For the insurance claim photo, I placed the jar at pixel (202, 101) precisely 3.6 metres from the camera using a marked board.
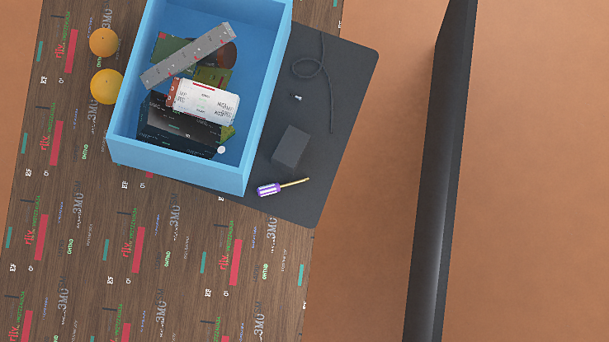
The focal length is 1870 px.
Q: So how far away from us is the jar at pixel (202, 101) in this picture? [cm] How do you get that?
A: Distance ≈ 360.0 cm (your figure)
There's nothing to calculate: the depth is 360.0 cm.
